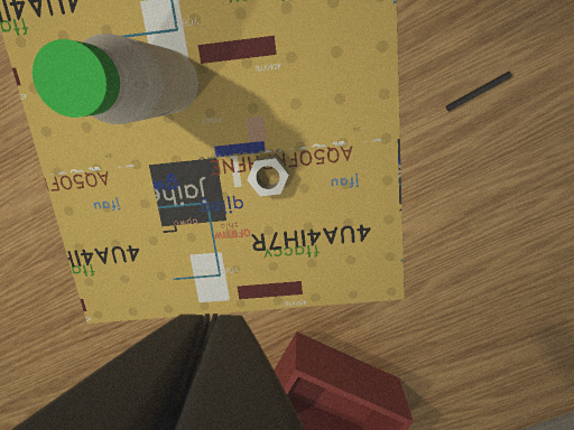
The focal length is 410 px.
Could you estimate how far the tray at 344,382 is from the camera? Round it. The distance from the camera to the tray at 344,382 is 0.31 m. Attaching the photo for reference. 0.31 m
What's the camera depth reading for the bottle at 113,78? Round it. Approx. 0.17 m
